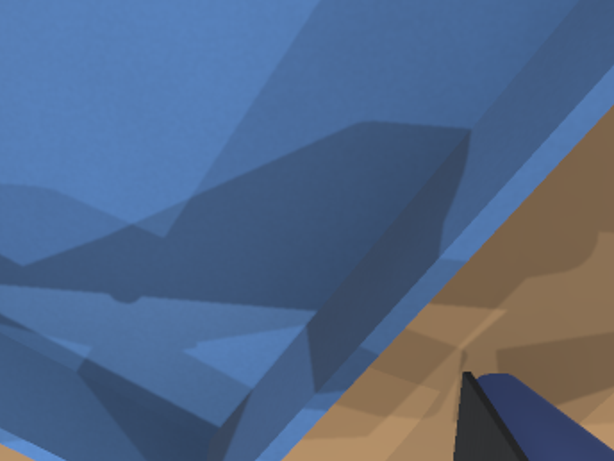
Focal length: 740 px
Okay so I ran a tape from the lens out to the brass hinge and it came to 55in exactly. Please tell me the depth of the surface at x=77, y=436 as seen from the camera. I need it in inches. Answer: 4
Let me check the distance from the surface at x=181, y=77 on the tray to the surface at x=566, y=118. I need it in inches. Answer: 1.7
